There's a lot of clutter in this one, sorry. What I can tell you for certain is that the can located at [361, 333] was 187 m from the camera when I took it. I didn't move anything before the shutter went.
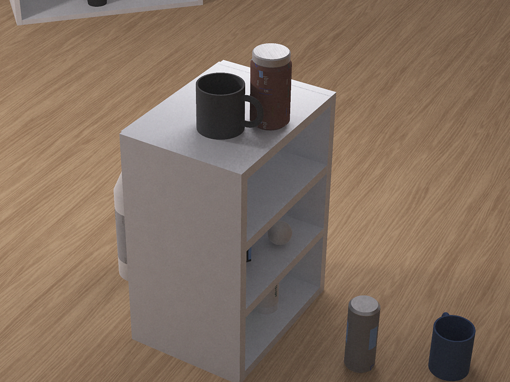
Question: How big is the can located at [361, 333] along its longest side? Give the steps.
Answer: 187 m can't be right, so I'll go by the picture.
Depth ≈ 186.5 cm
Opposite edges: (359, 373), (365, 295)
Apparent size = √((365 - 359)² + (373 - 295)²) = 78 px
Focal length ≈ 1110 px
Real size = depth × apparent size / focal length = 186.5 × 78 / 1110 = 13.1 cm
